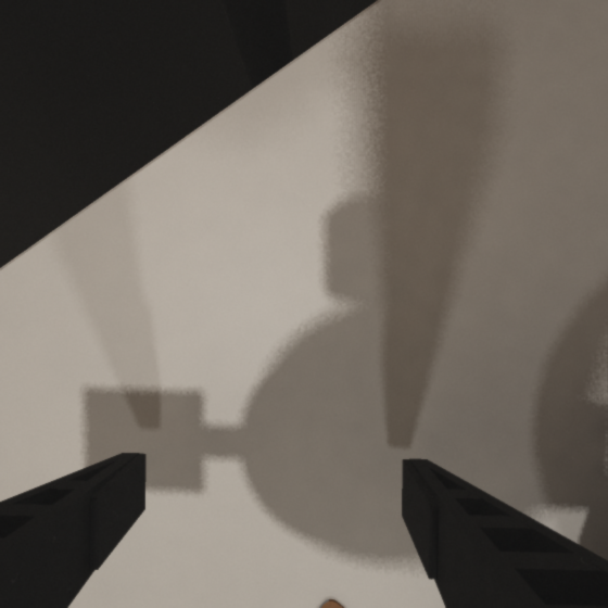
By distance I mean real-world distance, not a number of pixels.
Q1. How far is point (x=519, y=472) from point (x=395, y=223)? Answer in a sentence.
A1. Measured point to point, point (x=519, y=472) and point (x=395, y=223) are 90 millimetres apart.

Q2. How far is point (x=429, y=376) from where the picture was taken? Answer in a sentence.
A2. The distance between the lens and point (x=429, y=376) is 103 millimetres.

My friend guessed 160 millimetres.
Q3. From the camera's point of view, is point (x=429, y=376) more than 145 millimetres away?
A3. no

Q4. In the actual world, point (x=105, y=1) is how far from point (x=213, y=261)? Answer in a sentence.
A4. From point (x=105, y=1) to point (x=213, y=261) it is 1326 millimetres.

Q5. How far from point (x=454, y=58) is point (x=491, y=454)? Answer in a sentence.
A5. A string stretched from point (x=491, y=454) to point (x=454, y=58) would measure 125 millimetres.

